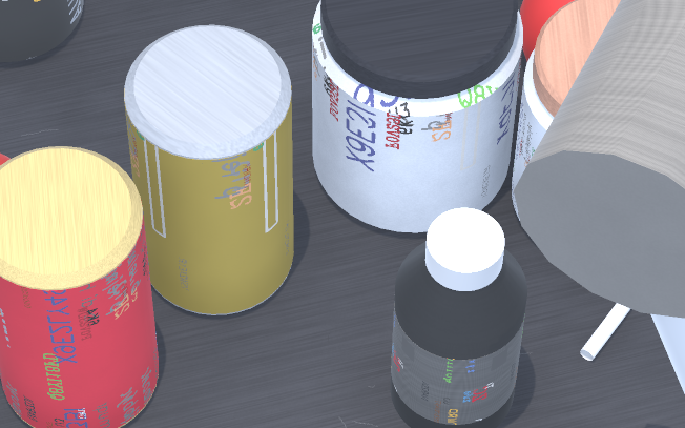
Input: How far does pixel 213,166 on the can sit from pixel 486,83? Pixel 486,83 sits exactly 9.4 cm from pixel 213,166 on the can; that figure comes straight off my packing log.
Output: 9.4 cm
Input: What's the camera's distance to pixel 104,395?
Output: 74.9 cm
